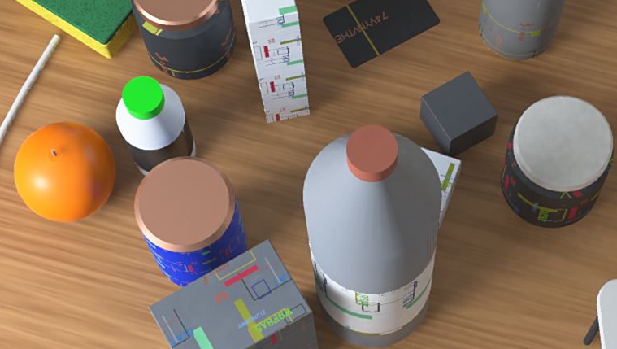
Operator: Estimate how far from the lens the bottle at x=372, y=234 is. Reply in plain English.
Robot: The depth is 33.9 in.
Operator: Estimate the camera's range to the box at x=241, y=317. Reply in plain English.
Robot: Close to 37.3 in.
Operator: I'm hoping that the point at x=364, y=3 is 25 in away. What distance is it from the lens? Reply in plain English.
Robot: About 47.1 in from the camera.
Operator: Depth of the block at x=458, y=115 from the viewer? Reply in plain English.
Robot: Approximately 43.8 in.
